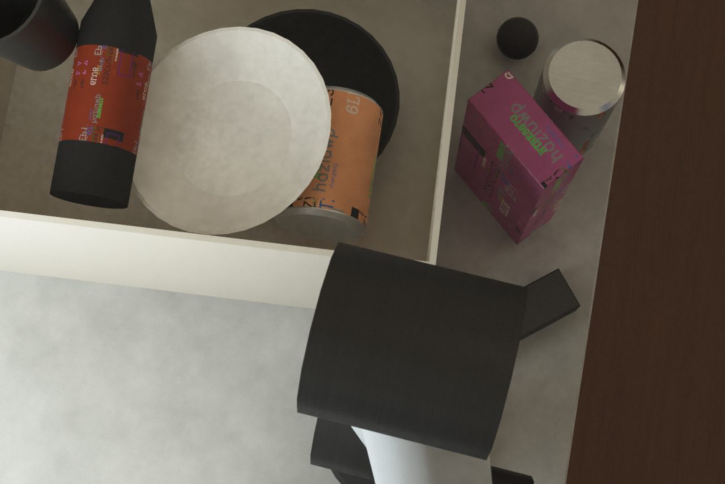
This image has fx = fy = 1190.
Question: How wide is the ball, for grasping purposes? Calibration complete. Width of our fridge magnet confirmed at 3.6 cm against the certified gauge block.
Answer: 3.7 cm.

